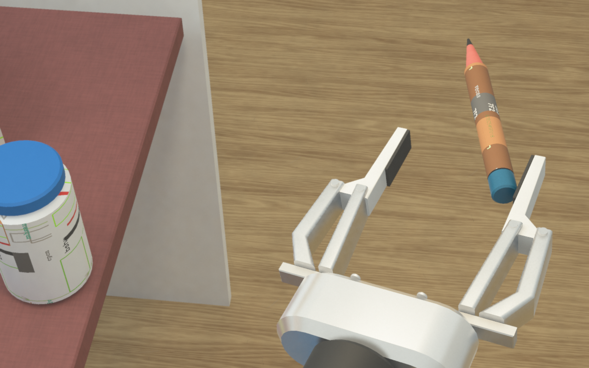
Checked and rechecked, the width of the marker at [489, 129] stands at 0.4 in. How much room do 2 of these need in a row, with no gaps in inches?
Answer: 0.8
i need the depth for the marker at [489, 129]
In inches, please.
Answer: 16
